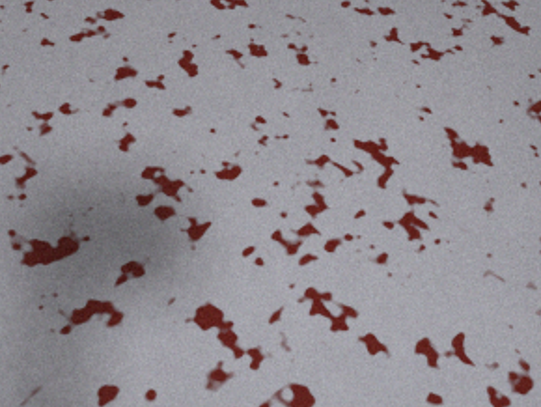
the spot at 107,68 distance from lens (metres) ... 0.226
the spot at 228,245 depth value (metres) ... 0.186
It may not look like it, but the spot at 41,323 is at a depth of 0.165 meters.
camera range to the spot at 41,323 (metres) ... 0.165
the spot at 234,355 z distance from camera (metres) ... 0.164
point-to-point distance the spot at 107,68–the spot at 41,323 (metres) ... 0.104
